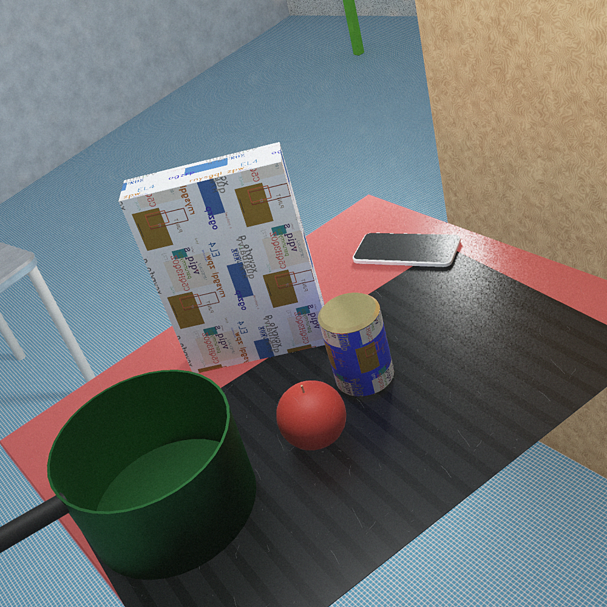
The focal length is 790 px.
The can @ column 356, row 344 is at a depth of 90.8cm.
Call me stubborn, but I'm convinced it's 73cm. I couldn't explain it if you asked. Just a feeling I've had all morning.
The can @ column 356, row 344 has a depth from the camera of 90.8cm.
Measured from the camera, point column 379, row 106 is 323.4cm away.
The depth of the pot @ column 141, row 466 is 95.3cm.
